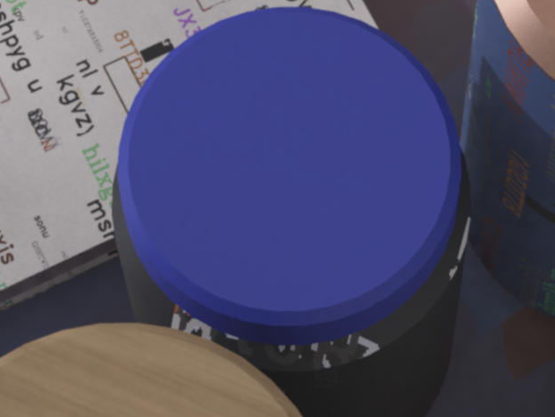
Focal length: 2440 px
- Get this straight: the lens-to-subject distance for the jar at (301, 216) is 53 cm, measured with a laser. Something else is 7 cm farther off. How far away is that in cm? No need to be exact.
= 60
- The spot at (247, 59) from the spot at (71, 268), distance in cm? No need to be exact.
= 14
